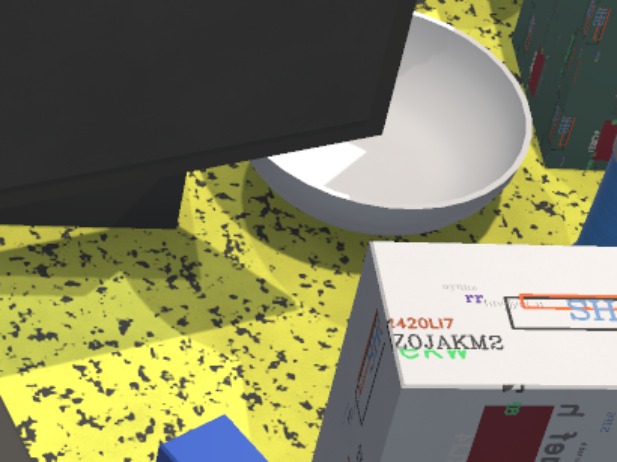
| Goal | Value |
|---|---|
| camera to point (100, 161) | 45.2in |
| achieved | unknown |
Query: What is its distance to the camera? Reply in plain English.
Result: 36.8in or so.
